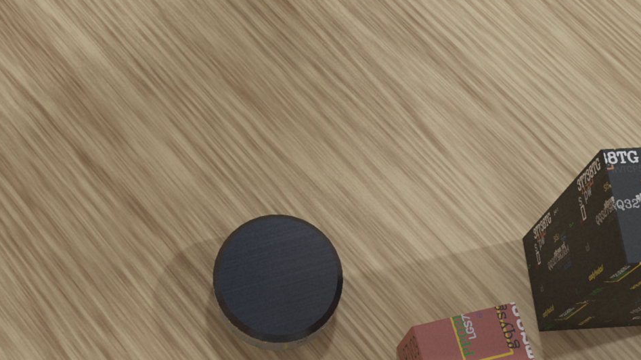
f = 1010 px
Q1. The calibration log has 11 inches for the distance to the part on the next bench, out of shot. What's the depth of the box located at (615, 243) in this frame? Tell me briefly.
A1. I'd estimate 21.1 inches.

